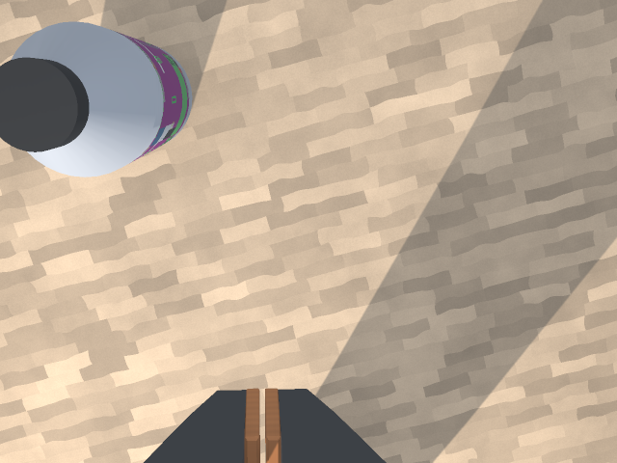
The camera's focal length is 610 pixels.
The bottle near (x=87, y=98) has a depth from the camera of 8 inches.
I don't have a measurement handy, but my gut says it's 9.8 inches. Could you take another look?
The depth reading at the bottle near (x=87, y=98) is 8 inches.
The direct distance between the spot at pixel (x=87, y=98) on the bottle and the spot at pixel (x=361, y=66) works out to 7.8 inches.
